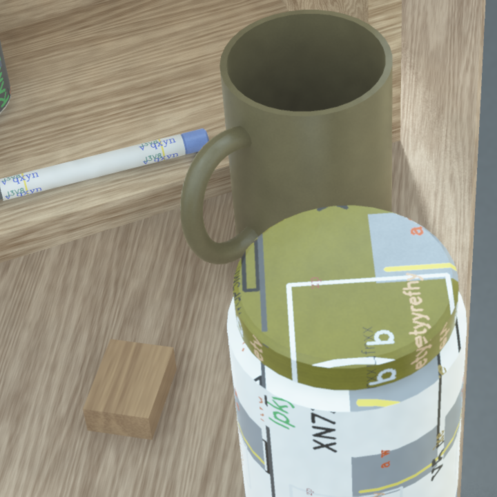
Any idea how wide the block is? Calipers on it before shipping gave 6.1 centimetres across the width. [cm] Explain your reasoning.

True size = 6.1 cm (from the question)
There's nothing to calculate: the width is 6.1 cm.
